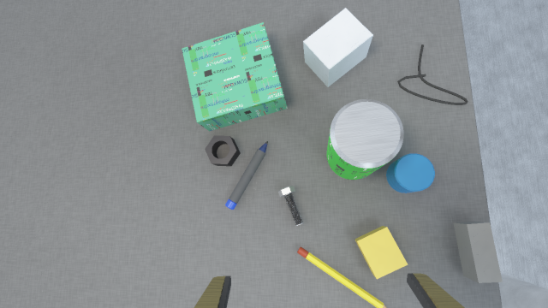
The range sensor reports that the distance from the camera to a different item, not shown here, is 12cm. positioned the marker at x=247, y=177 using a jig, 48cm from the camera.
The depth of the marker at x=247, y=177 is 48cm.
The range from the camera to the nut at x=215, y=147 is 50cm.
